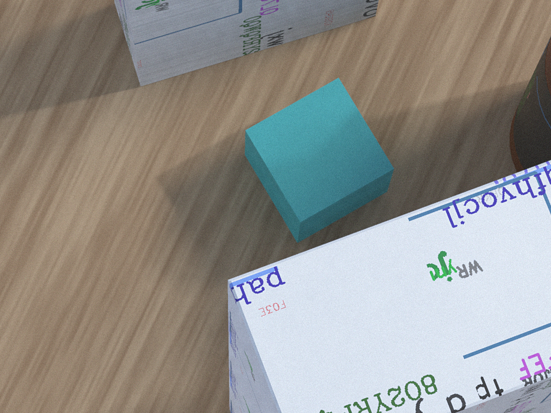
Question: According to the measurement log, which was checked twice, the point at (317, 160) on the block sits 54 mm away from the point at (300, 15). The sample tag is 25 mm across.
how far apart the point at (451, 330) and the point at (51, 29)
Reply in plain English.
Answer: The point at (451, 330) and the point at (51, 29) are 323 mm apart.

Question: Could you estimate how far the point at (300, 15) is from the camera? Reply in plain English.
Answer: Relative to the camera, the point at (300, 15) sits at a depth of 828 mm.

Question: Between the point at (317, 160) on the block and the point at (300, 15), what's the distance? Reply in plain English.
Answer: In the real scene, the point at (317, 160) on the block and the point at (300, 15) are separated by 54 mm, point to point.

